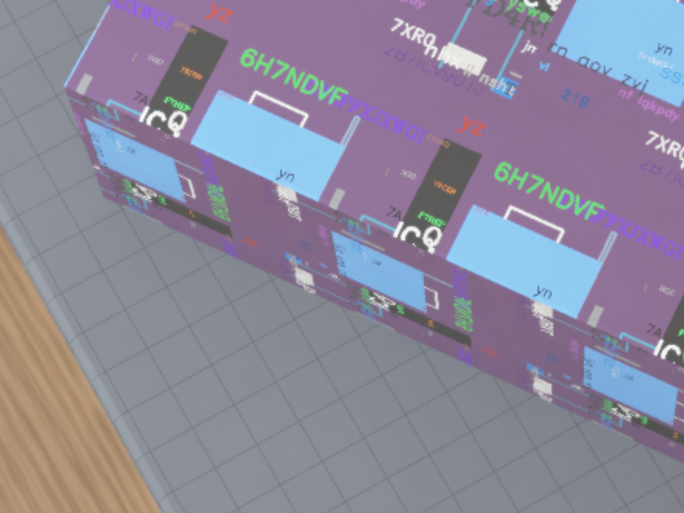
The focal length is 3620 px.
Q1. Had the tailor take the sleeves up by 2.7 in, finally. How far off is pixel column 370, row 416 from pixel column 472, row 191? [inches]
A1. 3.4 in

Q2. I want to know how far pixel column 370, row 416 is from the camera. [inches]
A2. 33.4 in

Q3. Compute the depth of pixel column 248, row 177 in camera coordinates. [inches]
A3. 31.2 in

